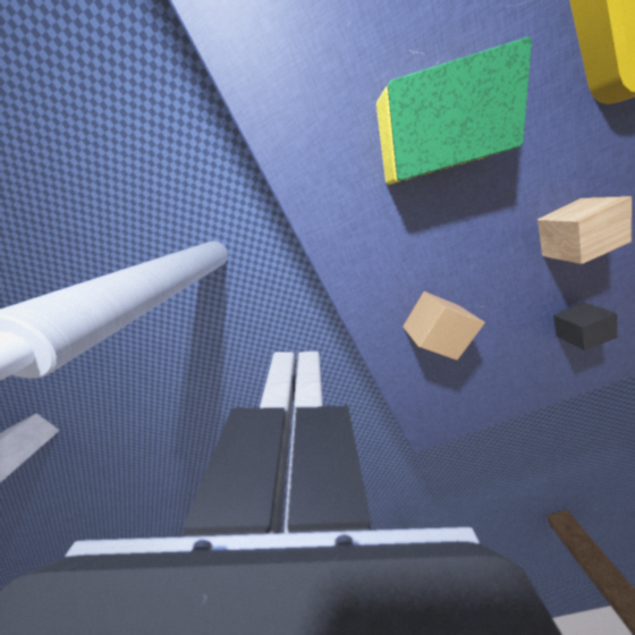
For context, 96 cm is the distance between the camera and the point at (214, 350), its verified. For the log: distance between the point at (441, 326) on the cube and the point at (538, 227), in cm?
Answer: 13.9 cm.
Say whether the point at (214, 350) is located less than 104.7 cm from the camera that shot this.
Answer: Yes.
